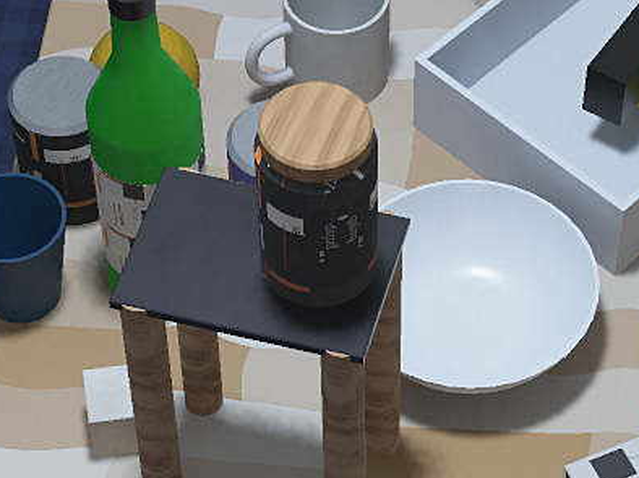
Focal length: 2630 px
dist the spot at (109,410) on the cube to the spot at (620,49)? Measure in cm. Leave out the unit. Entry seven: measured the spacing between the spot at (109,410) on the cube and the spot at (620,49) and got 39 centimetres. 39
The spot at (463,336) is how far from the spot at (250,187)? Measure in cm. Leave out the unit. 24
